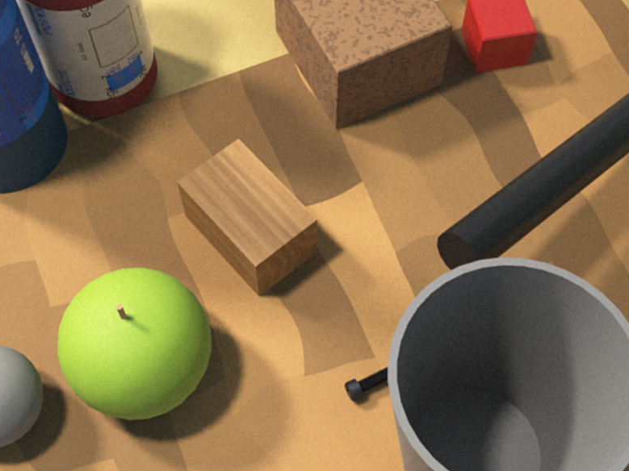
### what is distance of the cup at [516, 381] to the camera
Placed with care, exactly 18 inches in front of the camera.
18 inches

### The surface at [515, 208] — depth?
17 inches

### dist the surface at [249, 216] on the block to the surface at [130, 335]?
4 inches

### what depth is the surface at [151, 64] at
22 inches

